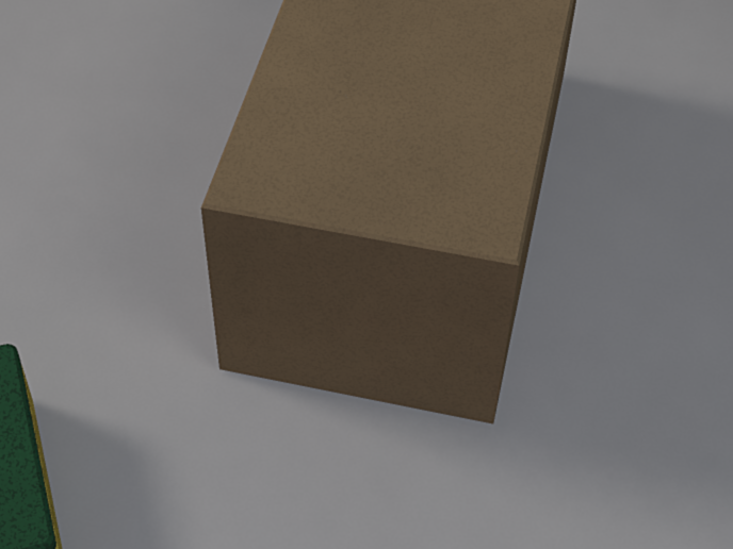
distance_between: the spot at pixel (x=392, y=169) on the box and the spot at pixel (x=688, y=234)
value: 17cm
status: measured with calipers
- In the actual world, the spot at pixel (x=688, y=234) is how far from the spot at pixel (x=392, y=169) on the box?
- 17cm.
